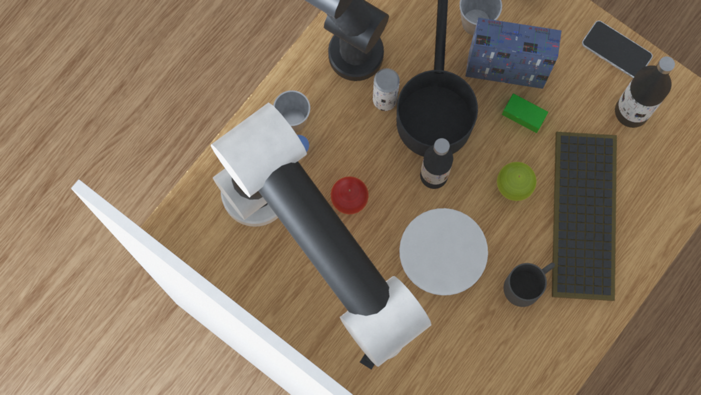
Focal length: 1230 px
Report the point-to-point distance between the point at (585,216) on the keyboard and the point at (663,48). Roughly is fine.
About 1.2 m apart.
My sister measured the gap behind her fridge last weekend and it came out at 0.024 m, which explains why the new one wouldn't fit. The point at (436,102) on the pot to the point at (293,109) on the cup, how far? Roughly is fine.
Approximately 0.3 m.
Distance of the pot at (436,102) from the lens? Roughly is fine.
I'd estimate 2.7 m.
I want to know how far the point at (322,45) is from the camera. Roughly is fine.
Depth: 2.7 m.
